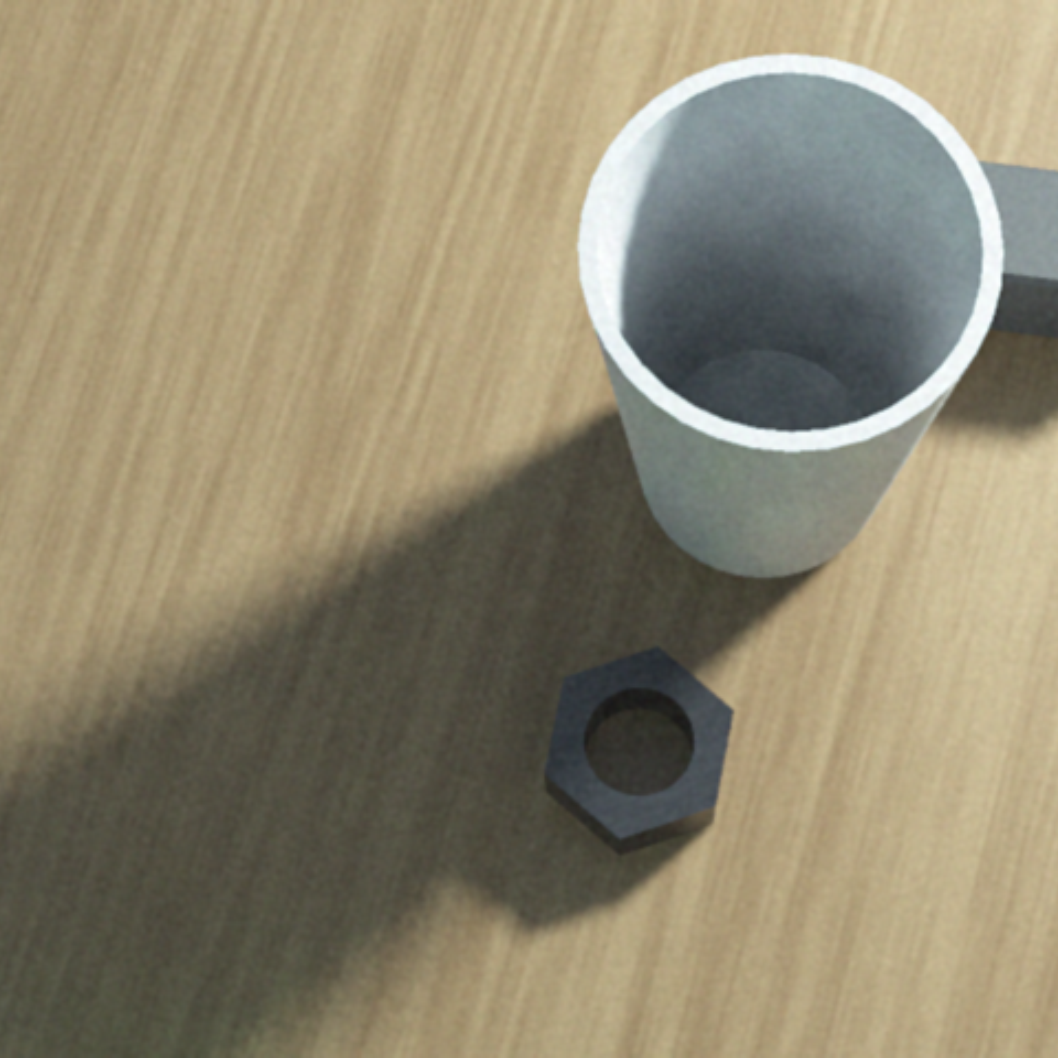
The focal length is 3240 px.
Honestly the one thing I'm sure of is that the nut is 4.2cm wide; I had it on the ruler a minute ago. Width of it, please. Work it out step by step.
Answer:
True size = 4.2 cm (your figure)
Answer: 4.2 cm
